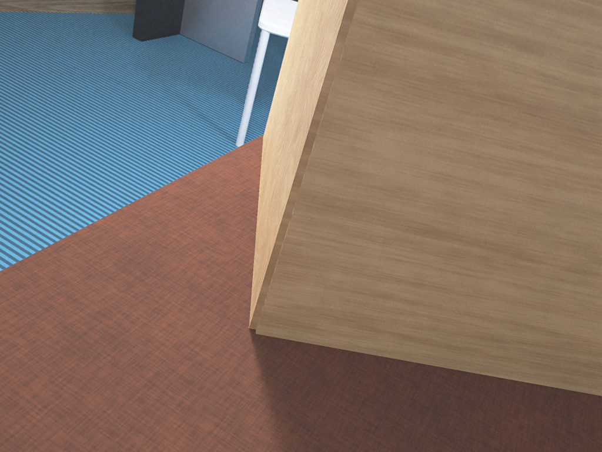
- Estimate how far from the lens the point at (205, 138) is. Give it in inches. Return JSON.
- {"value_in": 83.2}
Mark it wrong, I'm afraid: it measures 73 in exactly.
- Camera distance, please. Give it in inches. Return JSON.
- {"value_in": 73}
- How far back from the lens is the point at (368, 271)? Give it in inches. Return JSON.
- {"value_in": 10.6}
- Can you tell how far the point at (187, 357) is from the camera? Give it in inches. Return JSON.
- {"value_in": 10.5}
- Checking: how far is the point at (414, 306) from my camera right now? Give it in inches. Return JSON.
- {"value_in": 11.1}
